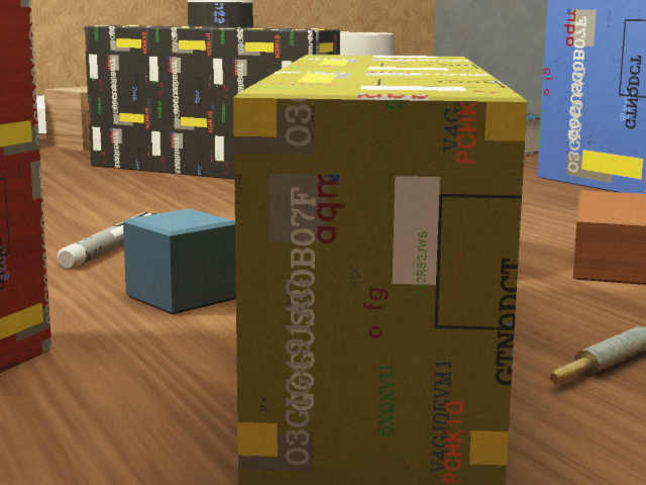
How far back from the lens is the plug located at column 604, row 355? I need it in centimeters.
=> 30.7
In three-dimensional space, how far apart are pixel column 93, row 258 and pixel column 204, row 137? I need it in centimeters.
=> 22.5
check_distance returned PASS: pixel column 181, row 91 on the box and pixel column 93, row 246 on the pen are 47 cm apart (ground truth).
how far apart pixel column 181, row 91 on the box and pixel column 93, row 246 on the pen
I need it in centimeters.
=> 47
